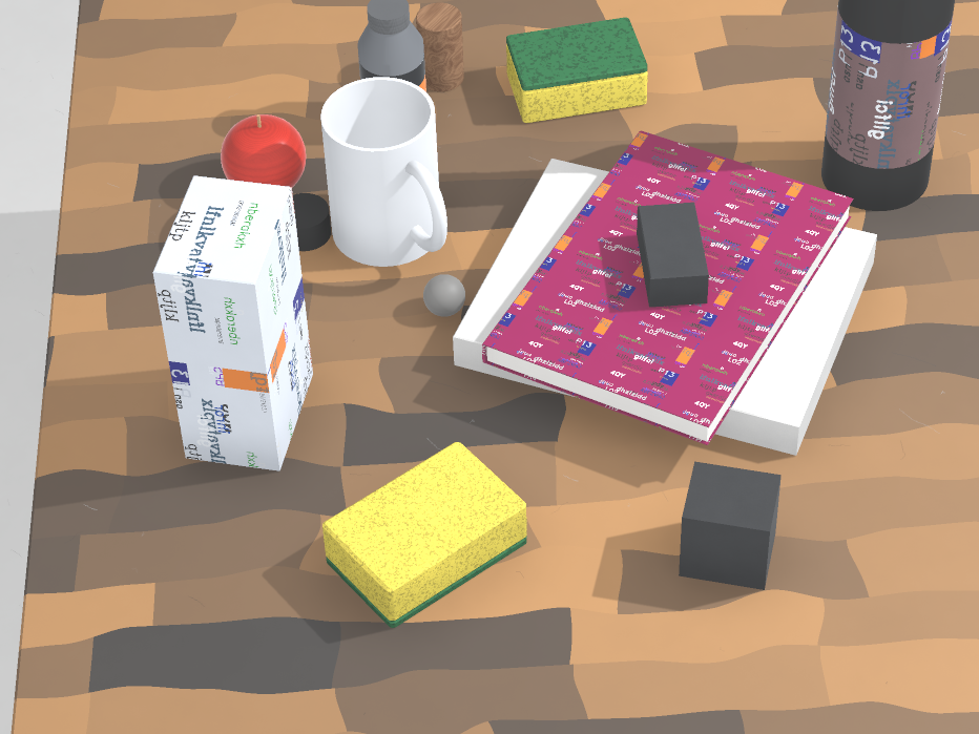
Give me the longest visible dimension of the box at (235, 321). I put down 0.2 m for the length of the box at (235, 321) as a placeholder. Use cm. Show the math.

Depth ≈ 151.7 cm
Endpoints: (216, 178), (249, 466)
Span in pixels = √((249 − 216)² + (466 − 178)²) = 290 px
Focal length ≈ 2400 px
Real span = depth × span in pixels ÷ focal length = 151.7 × 290 ÷ 2400 = 18.3 cm
